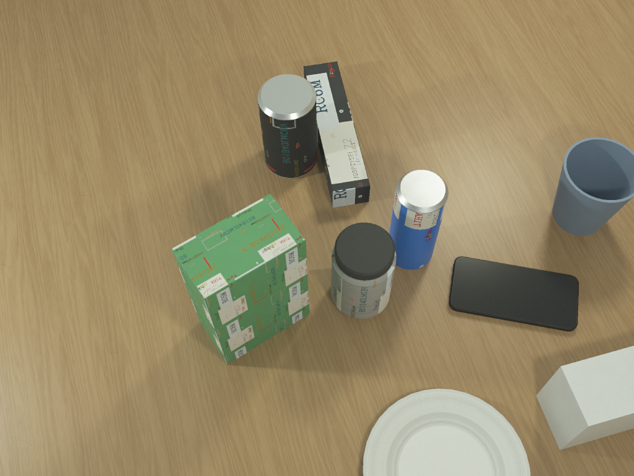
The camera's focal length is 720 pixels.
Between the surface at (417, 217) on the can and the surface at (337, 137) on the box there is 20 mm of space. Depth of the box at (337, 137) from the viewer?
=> Roughly 87.8 centimetres.
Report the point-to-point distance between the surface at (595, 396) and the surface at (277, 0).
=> Roughly 69.9 centimetres.
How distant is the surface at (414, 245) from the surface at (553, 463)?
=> Roughly 26 centimetres.
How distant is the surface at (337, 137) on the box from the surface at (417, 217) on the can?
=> About 20.1 centimetres, going by the photo. Is 20 mm a typo?
